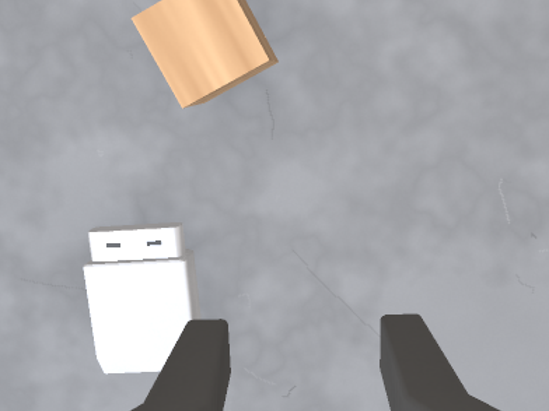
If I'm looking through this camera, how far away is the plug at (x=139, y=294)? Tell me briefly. Depth: 18.6 cm.
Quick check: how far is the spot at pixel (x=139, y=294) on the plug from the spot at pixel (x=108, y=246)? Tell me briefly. Close to 1.9 cm.
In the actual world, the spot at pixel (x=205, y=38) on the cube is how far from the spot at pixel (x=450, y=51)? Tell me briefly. Straight line: 7.8 cm.
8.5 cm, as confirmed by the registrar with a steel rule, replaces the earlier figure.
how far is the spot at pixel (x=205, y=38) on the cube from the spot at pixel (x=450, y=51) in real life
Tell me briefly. Straight line: 8.5 cm.
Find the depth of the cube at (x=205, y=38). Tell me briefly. The camera is 16 cm from the cube at (x=205, y=38).
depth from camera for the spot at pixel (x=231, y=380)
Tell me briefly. 22.2 cm from the camera.
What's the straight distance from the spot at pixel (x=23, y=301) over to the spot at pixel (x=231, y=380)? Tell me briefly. Straight line: 8.8 cm.
